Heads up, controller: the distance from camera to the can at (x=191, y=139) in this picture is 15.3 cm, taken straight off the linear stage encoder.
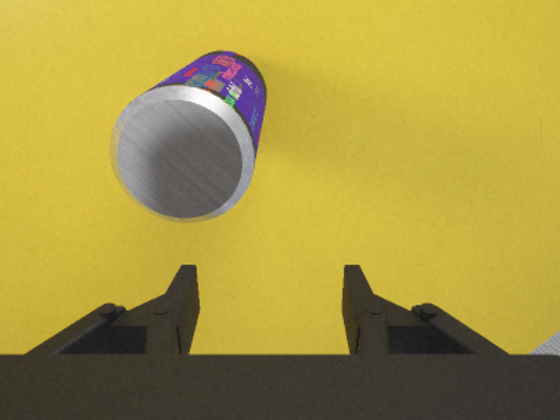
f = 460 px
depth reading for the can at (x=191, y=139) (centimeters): 15.3
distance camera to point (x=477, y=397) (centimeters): 8
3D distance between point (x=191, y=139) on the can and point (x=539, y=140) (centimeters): 23.2
